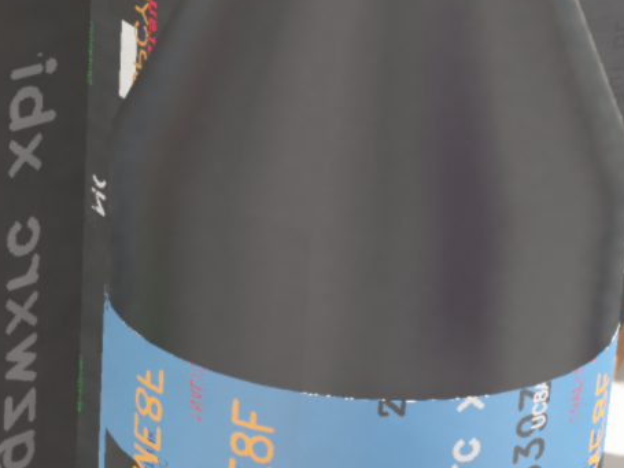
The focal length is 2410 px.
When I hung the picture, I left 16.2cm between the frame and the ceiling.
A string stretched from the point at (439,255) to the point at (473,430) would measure 2.3cm.
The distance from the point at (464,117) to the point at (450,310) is 2.2cm.
